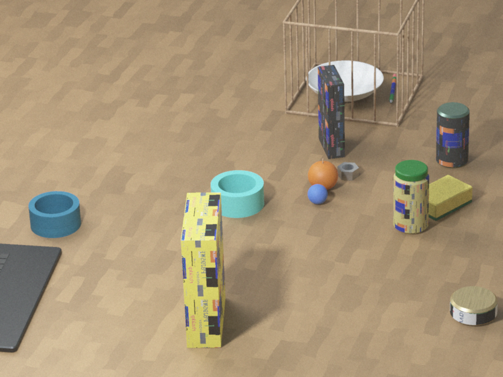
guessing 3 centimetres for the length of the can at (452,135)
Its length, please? 13 centimetres
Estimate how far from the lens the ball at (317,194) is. 387 centimetres
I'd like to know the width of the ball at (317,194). 4 centimetres
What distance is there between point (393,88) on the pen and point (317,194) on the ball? 52 centimetres
